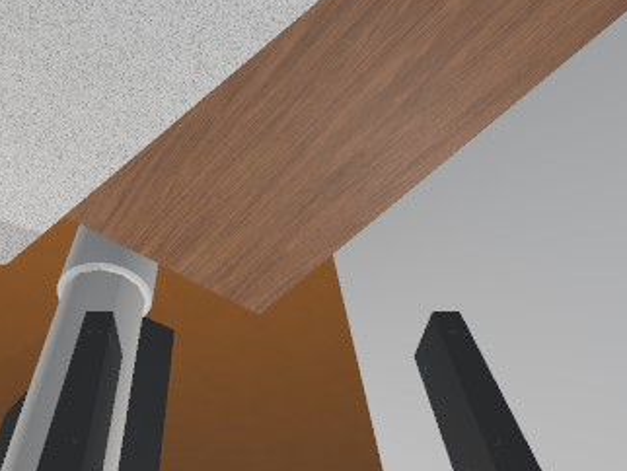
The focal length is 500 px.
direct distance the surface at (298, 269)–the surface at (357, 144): 5.6 inches.
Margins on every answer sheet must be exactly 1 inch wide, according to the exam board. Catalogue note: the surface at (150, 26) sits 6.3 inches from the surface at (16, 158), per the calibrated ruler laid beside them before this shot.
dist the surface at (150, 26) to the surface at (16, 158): 6.3 inches.
